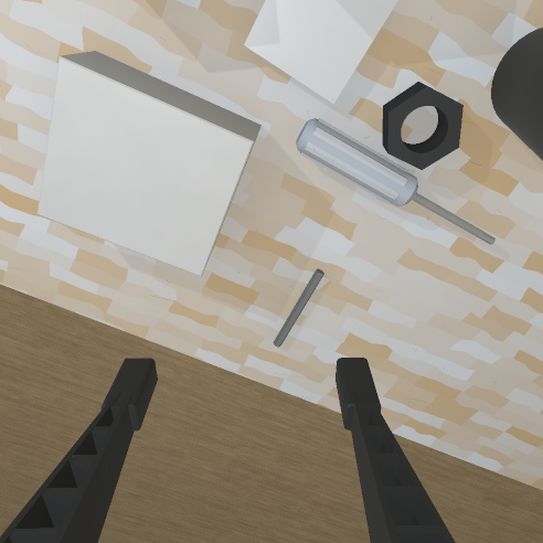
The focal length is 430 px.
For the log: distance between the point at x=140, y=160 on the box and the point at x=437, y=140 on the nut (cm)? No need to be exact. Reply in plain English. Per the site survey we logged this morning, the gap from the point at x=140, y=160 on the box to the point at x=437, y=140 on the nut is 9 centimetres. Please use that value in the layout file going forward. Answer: Straight-line distance, the point at x=140, y=160 on the box to the point at x=437, y=140 on the nut: 9 centimetres.
